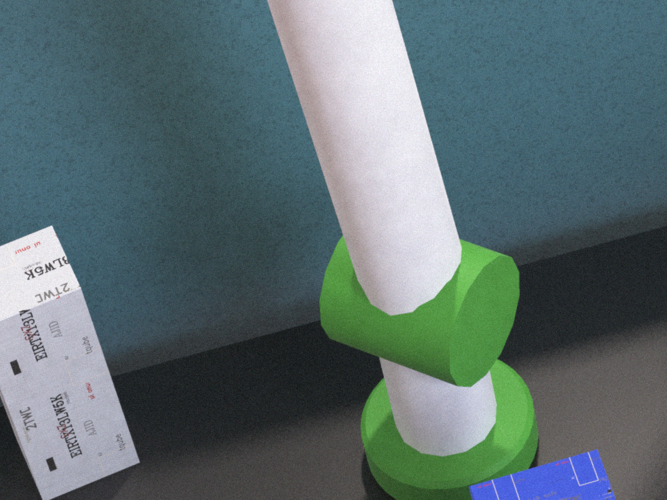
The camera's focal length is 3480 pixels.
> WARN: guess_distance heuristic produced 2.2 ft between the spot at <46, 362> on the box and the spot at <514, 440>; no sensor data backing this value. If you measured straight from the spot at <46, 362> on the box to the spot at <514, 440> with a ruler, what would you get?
Estimated: 1.1 ft.
